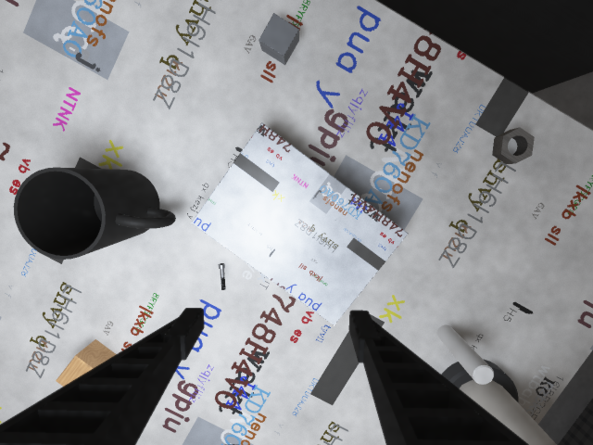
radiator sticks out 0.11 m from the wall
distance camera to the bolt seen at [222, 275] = 0.386 m.
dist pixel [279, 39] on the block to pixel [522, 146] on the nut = 0.276 m.
